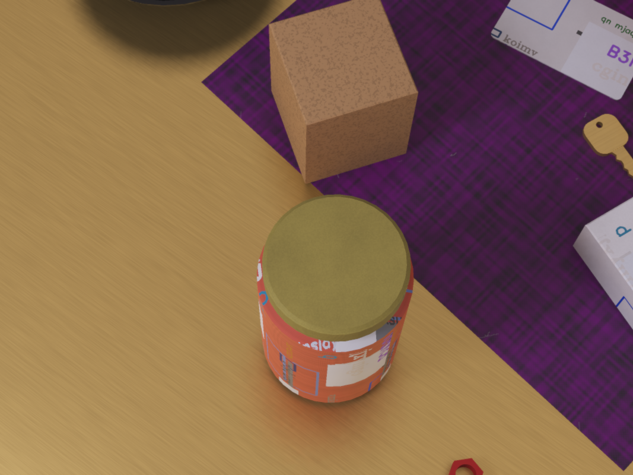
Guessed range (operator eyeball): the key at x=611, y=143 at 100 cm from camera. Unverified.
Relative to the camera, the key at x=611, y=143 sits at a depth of 71 cm.
